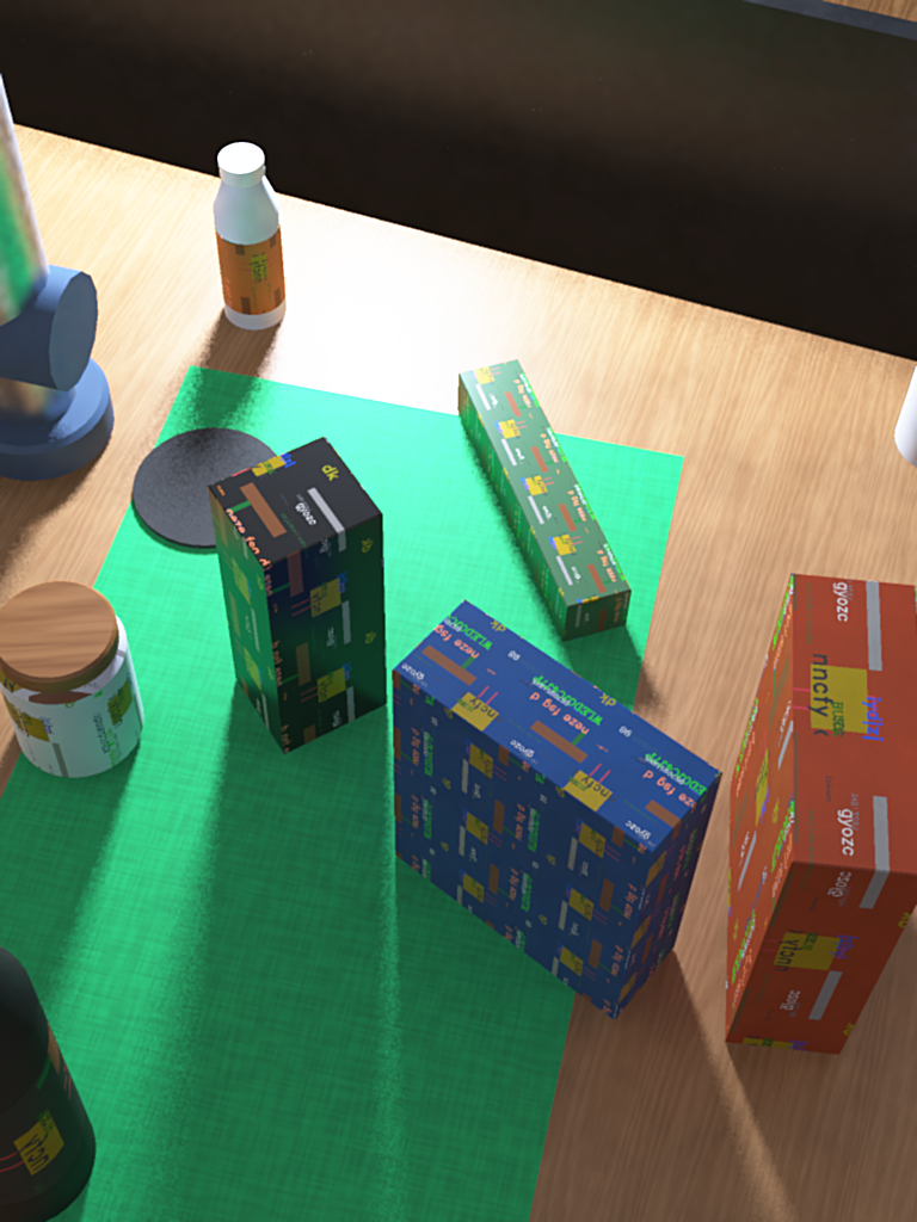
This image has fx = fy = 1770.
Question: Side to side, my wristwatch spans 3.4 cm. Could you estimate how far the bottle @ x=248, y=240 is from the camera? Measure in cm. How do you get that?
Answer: Actual span: about 4.5 cm
Endpoints: (217, 239), (281, 232)
Apparent span = sqrt((281 - 217)^2 + (239 - 232)^2) = 64 px
Depth = focal length * actual span / apparent span = 1770 * 4.5 / 64 = 124.5 cm
